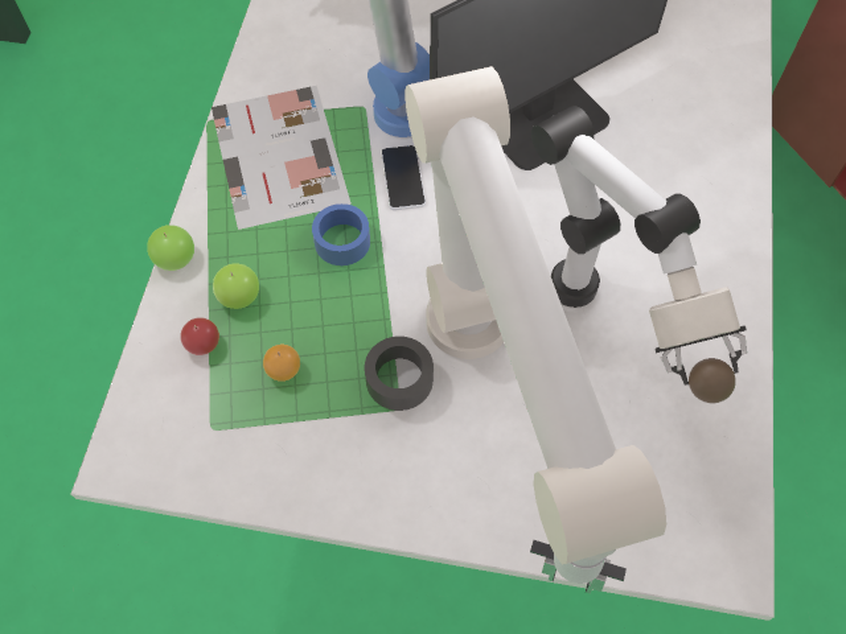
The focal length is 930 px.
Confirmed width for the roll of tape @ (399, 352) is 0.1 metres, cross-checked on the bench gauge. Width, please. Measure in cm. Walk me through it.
Physical span = 10.0 cm (your figure)
So the width is 10.0 cm.
